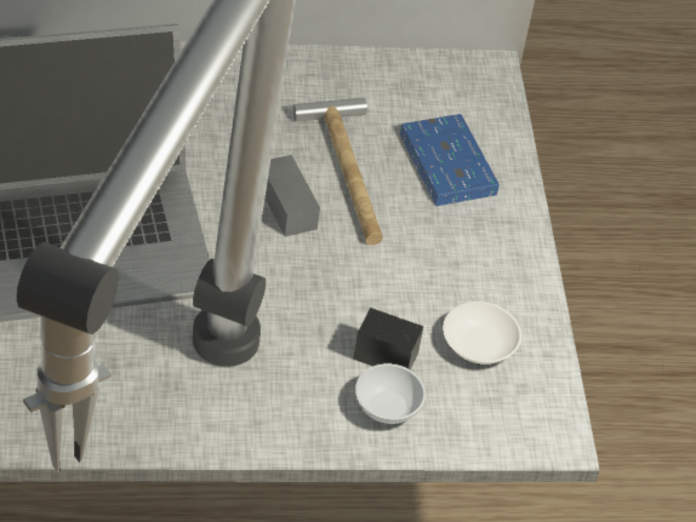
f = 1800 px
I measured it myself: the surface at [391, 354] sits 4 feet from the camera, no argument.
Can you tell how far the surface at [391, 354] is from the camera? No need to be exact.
4 feet
